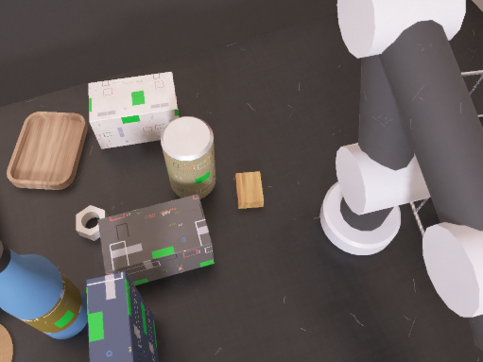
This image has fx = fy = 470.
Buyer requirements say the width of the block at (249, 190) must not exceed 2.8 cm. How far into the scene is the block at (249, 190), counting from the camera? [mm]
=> 659
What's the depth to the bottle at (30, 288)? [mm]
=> 443
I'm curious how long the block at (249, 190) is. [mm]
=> 50
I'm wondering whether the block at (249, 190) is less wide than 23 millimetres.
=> no
